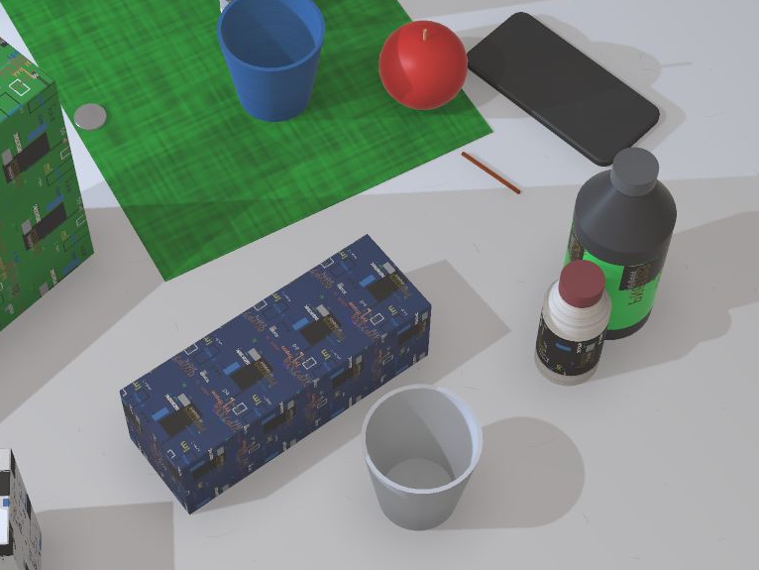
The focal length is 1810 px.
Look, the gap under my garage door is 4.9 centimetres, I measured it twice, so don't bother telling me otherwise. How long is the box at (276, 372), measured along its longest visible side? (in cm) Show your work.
Distance ≈ 122.0 cm
Edges: (146, 458), (411, 281)
Apparent size = √((411 − 146)² + (458 − 281)²) = 319 px
True size = distance × apparent size / focal length = 122.0 × 319 / 1810 = 21.5 cm
